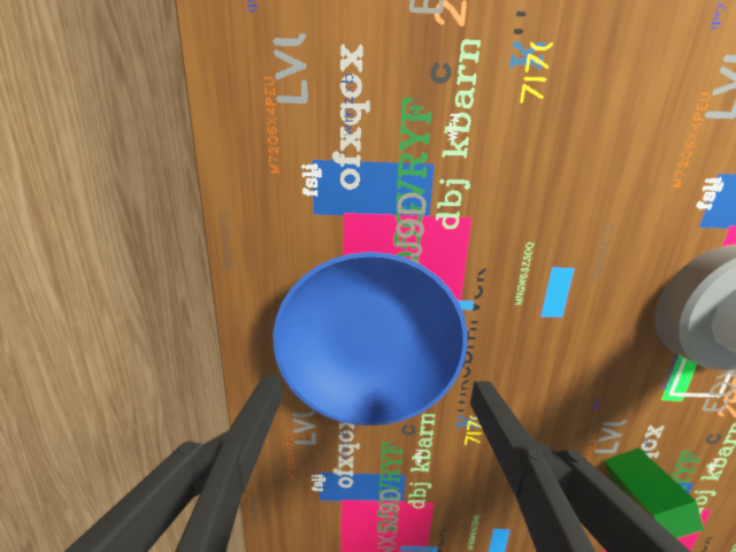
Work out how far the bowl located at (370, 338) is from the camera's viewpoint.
211 mm
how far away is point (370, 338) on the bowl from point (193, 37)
218 mm
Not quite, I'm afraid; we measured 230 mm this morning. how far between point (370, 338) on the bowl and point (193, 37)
230 mm
